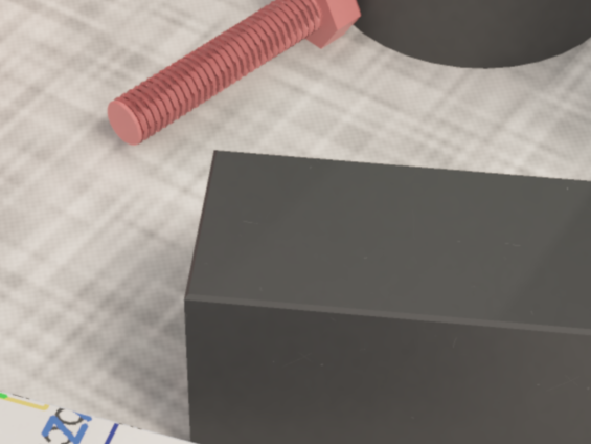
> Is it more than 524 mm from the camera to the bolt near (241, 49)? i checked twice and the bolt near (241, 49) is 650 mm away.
yes
